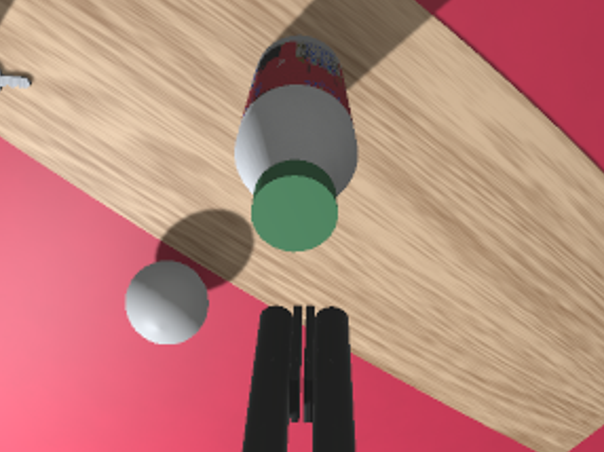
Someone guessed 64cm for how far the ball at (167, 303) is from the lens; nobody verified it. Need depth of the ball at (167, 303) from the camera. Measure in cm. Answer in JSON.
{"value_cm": 37.3}
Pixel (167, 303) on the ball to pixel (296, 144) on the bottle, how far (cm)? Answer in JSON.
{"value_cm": 19}
